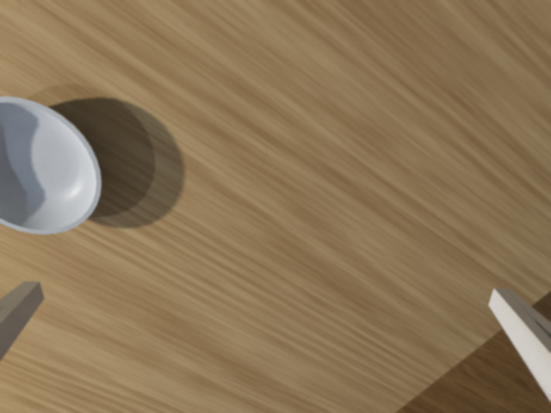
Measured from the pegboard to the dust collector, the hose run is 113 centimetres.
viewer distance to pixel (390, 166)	26 centimetres
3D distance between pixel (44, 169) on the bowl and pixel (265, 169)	14 centimetres
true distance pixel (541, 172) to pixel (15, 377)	44 centimetres
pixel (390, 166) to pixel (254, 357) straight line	19 centimetres
